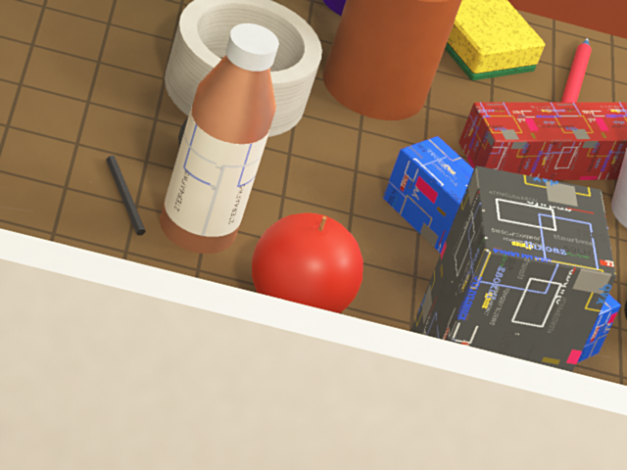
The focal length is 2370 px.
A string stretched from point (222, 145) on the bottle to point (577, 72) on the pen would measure 398 mm.
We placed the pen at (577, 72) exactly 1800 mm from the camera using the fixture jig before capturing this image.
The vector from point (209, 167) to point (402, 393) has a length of 392 mm.
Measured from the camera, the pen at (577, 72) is 1800 mm away.
